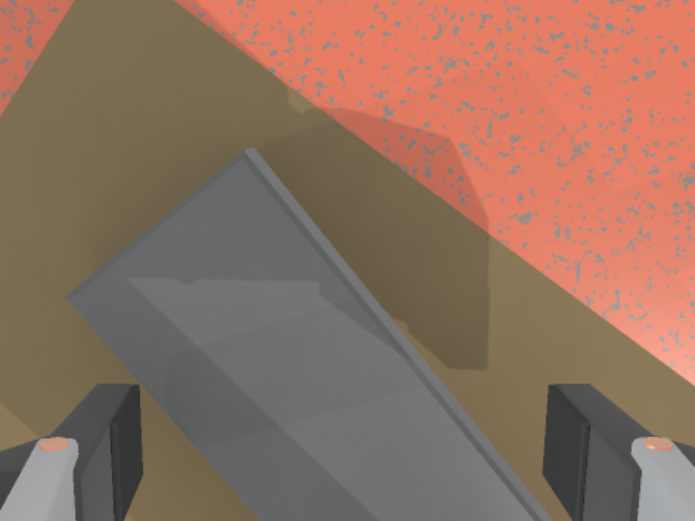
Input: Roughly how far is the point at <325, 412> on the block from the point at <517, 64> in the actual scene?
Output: Around 9.3 cm.
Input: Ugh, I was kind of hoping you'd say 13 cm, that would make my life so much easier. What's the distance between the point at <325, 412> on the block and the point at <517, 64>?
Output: Close to 9.3 cm.
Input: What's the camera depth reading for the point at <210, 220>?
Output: Around 16.2 cm.
